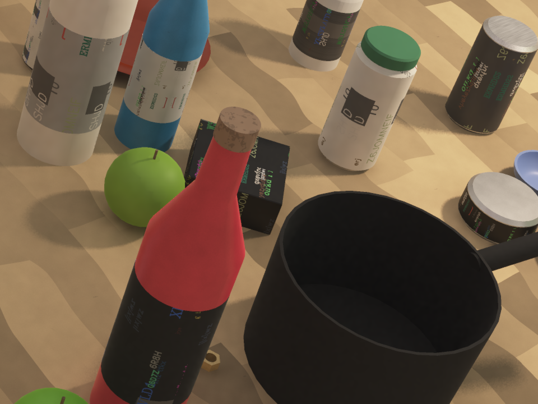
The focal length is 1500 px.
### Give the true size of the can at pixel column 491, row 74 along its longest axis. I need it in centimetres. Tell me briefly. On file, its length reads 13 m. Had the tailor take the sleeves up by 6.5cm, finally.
It looks closer to 13.4cm, so I'd double-check that 13 m.

